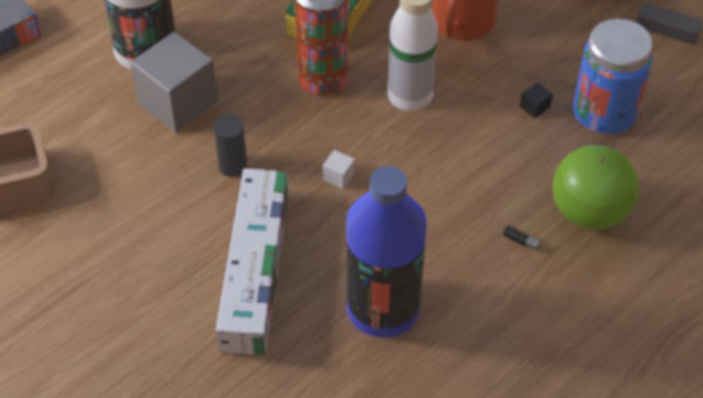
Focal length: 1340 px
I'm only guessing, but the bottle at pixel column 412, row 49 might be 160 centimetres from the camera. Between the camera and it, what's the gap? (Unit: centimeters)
131.5
